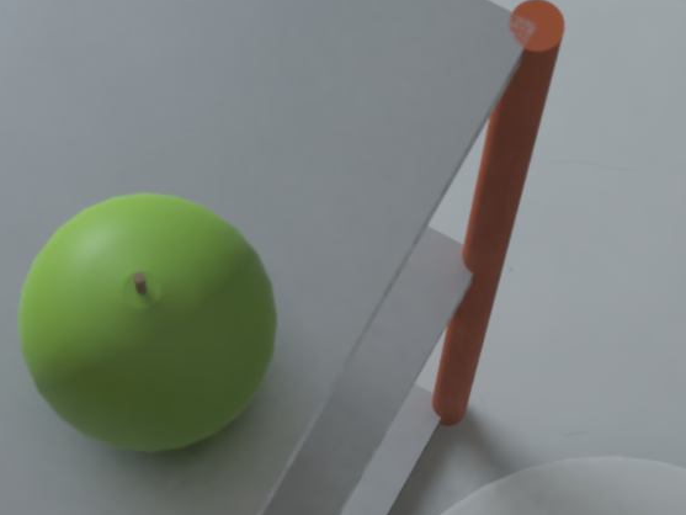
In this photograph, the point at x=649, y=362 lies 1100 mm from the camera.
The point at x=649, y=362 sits 1100 mm from the camera.
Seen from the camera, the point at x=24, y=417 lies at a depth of 663 mm.
